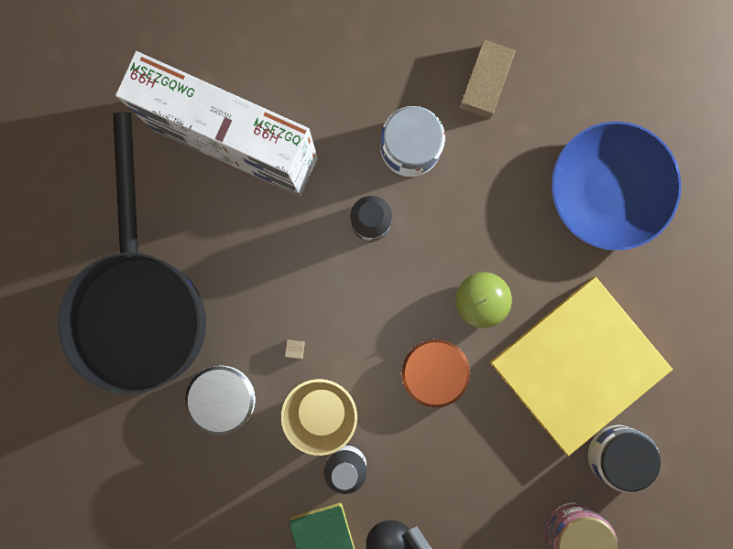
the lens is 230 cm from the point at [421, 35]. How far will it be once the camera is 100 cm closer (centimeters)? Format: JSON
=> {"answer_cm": 130}
